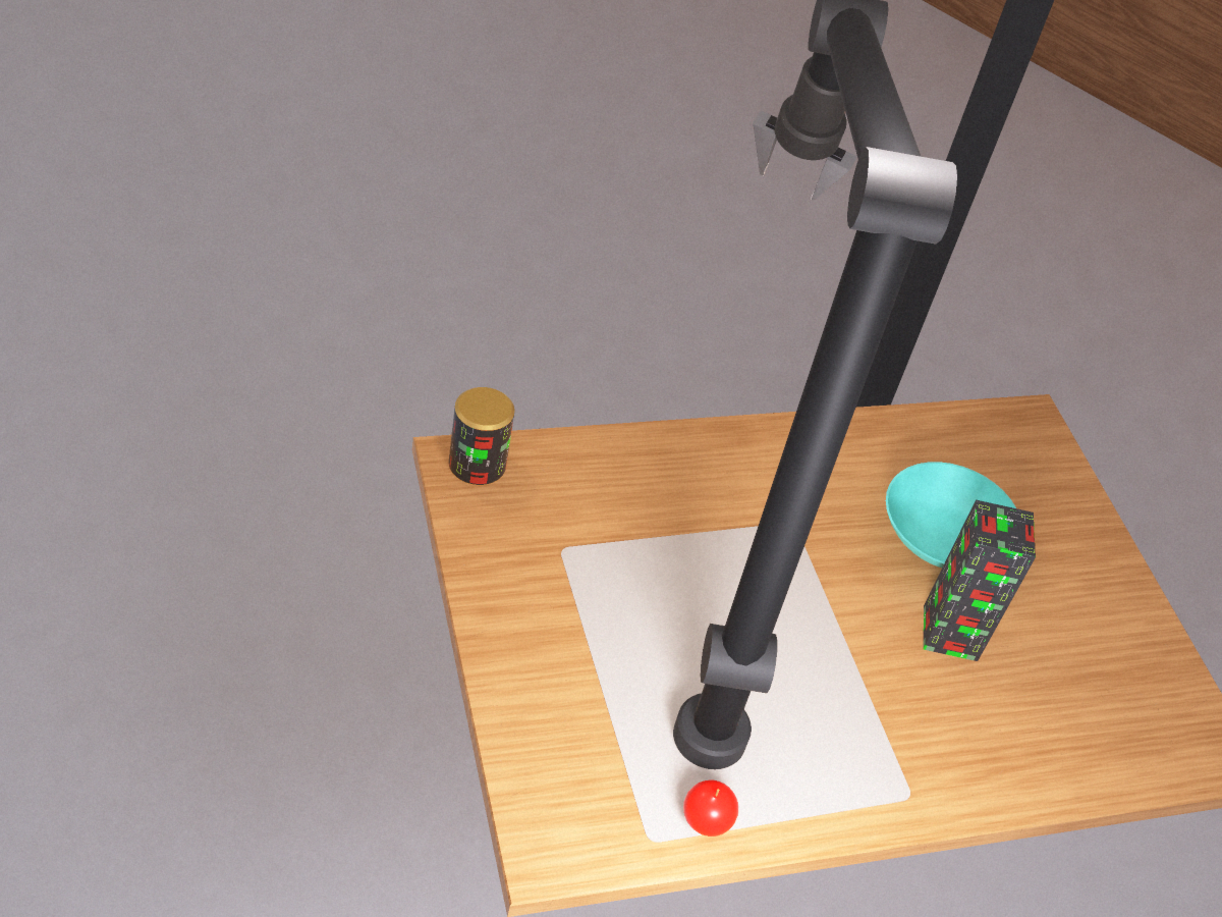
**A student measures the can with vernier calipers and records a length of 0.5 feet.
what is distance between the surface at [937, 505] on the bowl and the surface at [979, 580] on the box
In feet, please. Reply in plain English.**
I get 1.1 feet.

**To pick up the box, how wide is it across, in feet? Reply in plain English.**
0.4 feet wide.

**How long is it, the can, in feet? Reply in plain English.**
No need to estimate: it's 0.5 feet.

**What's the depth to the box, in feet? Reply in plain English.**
7.2 feet from the camera.

